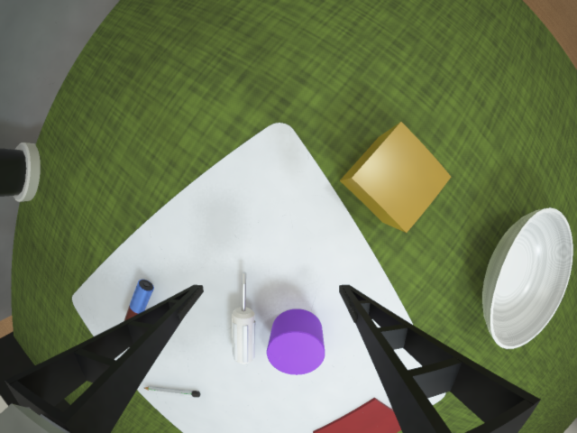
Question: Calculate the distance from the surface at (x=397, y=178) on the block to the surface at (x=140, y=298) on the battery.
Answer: About 25.2 centimetres

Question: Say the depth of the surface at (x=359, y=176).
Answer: About 15.2 centimetres

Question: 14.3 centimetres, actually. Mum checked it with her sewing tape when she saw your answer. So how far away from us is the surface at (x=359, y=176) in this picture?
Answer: 14.3 centimetres

